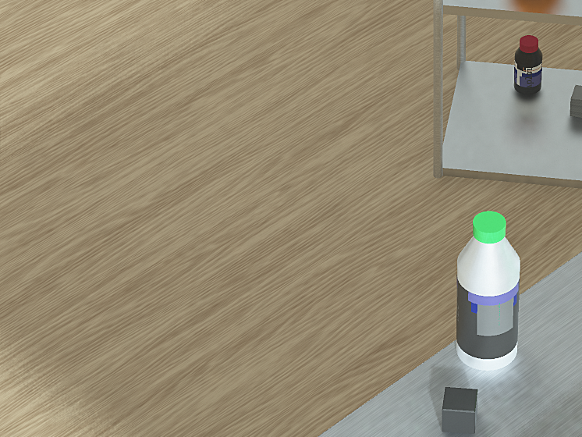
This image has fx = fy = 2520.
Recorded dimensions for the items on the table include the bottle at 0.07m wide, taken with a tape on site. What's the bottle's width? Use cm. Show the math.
Real span ≈ 7.0 cm (your figure)
No estimate is needed, so the answer is 7.0 cm.
